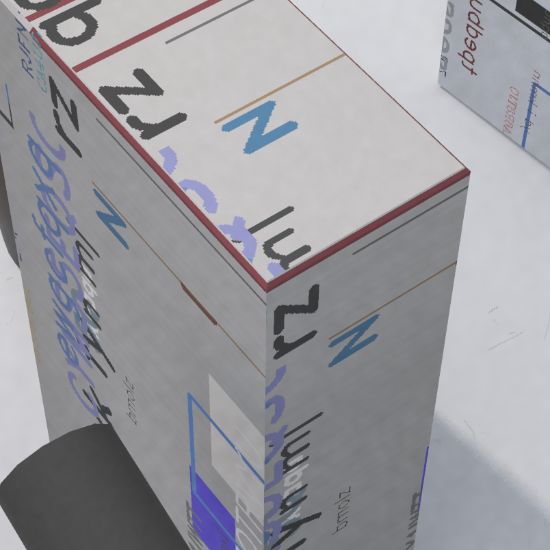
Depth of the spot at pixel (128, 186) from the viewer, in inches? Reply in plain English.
Relative to the camera, the spot at pixel (128, 186) sits at a depth of 11 inches.
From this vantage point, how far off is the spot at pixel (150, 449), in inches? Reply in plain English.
The scene depth at the spot at pixel (150, 449) is 13.5 inches.
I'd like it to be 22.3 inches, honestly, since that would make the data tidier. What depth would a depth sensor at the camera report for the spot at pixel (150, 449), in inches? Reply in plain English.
In camera coordinates, the spot at pixel (150, 449) has a depth of 13.5 inches.
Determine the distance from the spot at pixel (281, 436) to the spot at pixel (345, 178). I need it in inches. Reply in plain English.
From the spot at pixel (281, 436) to the spot at pixel (345, 178) it is 1.9 inches.
